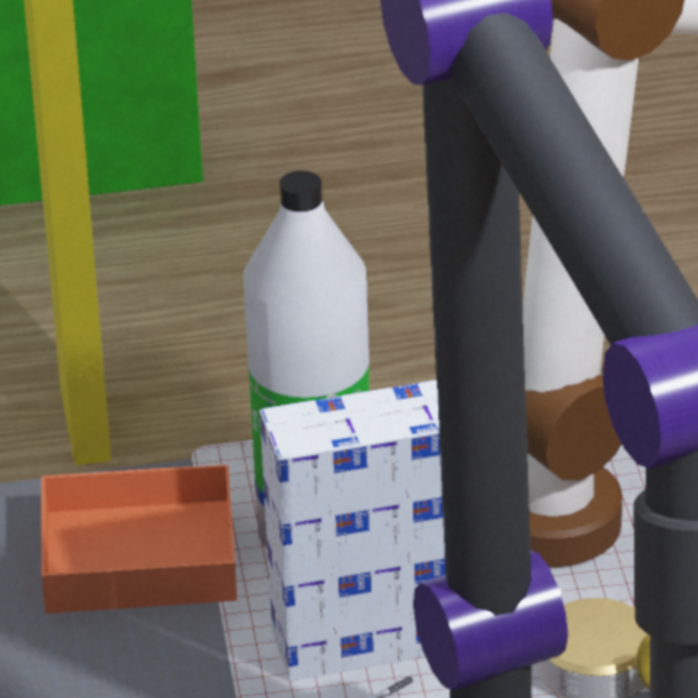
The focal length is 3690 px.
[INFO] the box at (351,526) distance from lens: 2.57 m
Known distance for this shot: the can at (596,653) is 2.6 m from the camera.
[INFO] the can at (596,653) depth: 2.6 m
